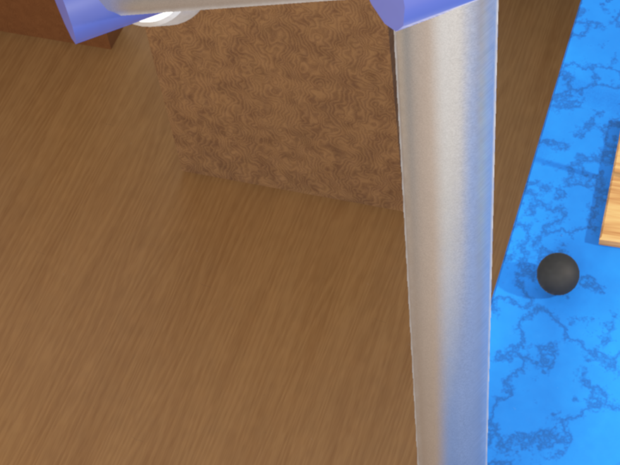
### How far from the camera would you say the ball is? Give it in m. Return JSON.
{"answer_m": 1.4}

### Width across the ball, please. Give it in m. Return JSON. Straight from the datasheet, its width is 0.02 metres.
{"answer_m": 0.02}

